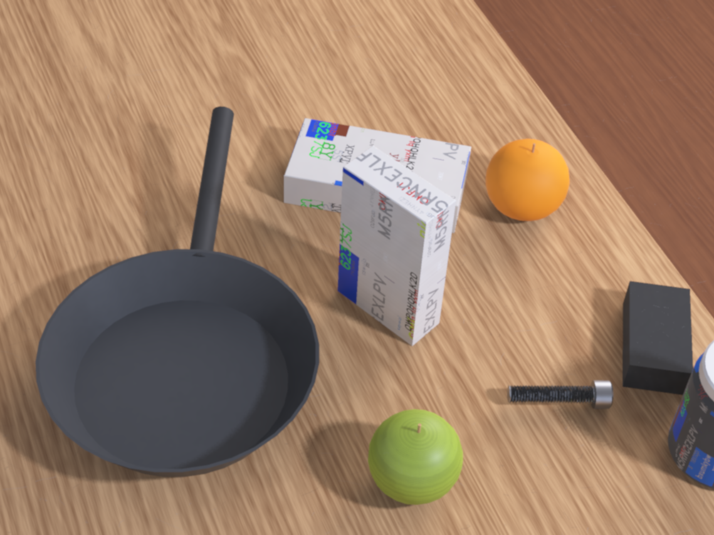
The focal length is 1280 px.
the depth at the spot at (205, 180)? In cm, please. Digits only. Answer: 121.9
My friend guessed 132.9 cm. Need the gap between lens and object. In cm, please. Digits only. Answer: 121.9
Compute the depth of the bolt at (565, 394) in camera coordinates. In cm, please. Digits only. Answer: 111.9
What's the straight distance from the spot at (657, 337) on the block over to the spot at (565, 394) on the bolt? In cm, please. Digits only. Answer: 10.2
